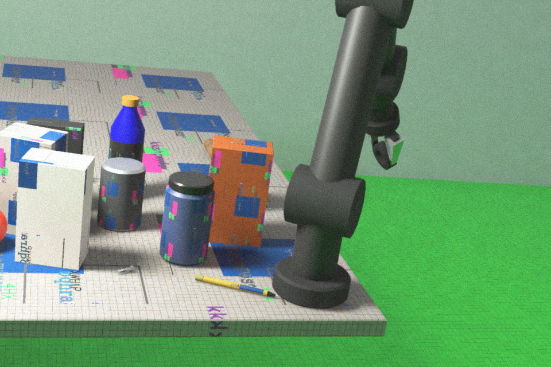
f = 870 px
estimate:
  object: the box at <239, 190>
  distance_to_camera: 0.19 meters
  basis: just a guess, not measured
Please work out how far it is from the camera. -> About 1.46 meters.
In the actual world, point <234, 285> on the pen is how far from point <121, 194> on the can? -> About 0.26 meters.
